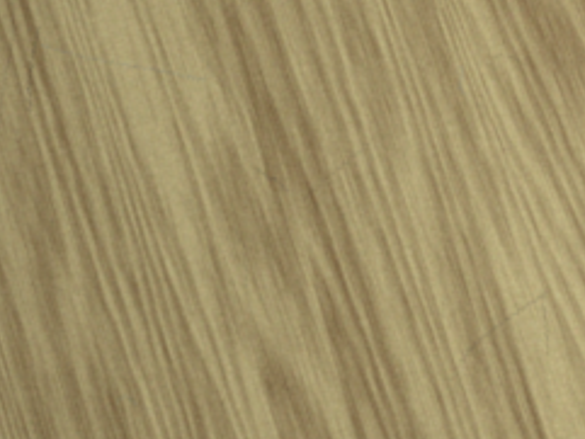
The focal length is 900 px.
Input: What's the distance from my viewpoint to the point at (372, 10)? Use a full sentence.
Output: The camera is separated from the point at (372, 10) by 8.6in.
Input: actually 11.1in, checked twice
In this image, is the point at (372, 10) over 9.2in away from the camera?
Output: Yes
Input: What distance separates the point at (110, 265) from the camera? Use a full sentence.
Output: The point at (110, 265) is at a depth of 10.1in.
